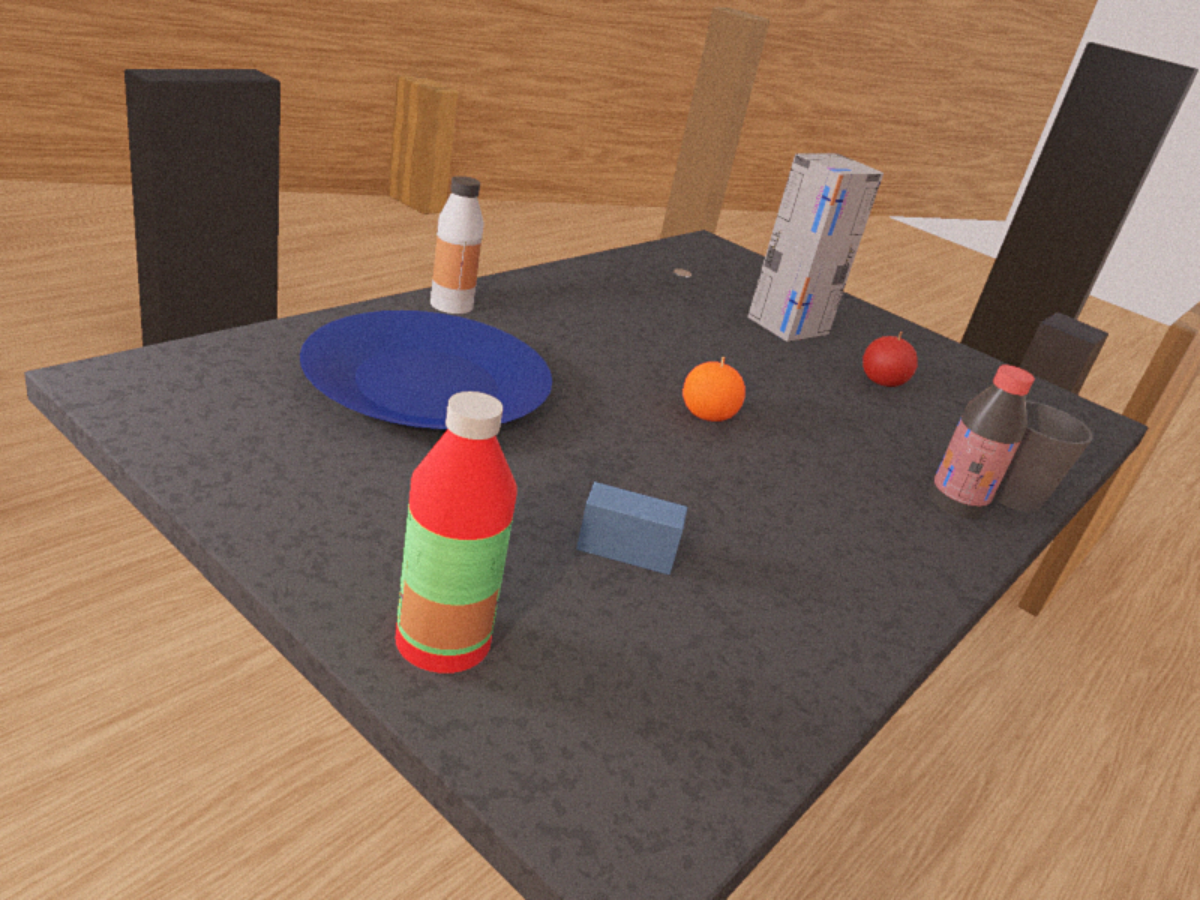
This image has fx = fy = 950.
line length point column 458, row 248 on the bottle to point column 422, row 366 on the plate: 16 cm
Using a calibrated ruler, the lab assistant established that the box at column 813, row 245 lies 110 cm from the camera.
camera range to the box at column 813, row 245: 110 cm
